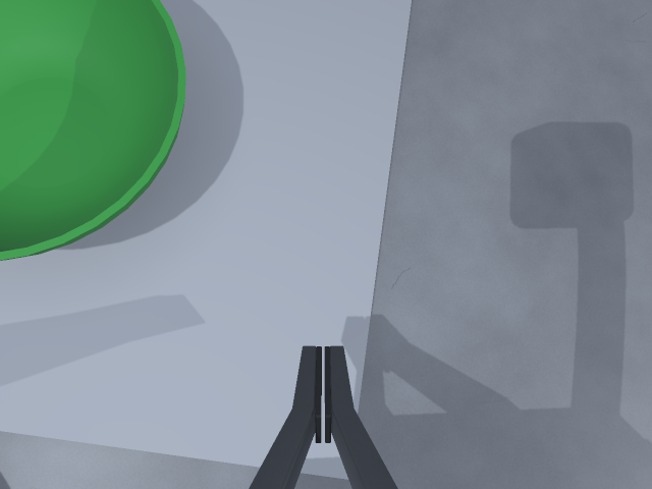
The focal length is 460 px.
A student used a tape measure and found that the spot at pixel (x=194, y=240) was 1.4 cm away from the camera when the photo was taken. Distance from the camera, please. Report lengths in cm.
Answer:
It looks closer to 21.6 cm, so I'd double-check that 1.4 cm.
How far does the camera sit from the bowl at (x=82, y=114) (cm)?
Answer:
Roughly 22 cm.
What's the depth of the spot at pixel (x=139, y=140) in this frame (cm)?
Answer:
Roughly 21.5 cm.
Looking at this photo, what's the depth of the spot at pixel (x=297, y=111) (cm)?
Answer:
Roughly 23.7 cm.
